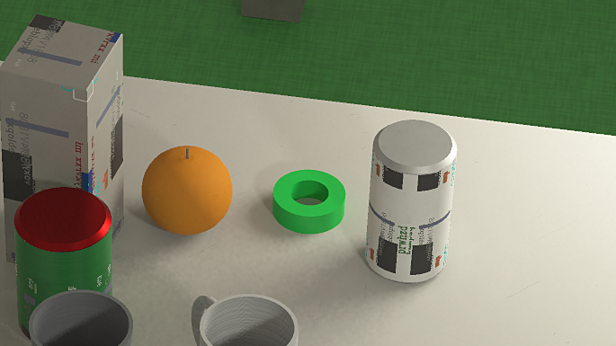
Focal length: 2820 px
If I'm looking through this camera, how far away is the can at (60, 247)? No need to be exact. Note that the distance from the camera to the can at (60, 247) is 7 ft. 7 ft.
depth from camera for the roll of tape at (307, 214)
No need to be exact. Approx. 8 ft.
